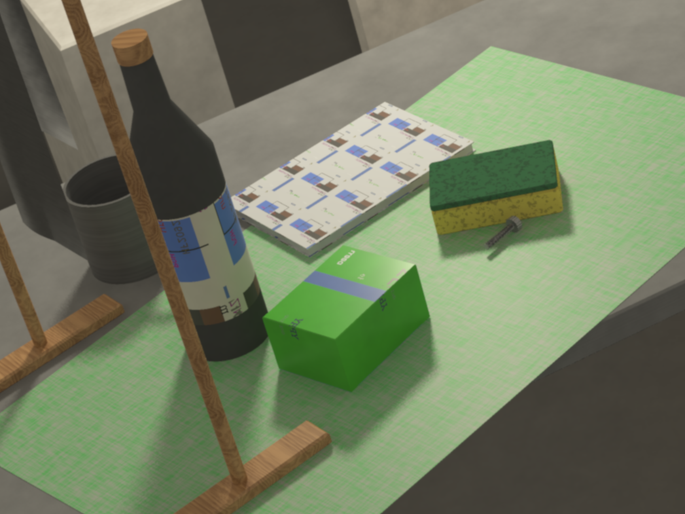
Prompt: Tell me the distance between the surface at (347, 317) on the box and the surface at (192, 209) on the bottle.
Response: 0.16 m.

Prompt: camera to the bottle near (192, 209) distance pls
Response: 1.76 m.

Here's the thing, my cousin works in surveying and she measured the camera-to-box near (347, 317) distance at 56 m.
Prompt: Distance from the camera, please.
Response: It looks closer to 1.76 m, so I'd double-check that 56 m.

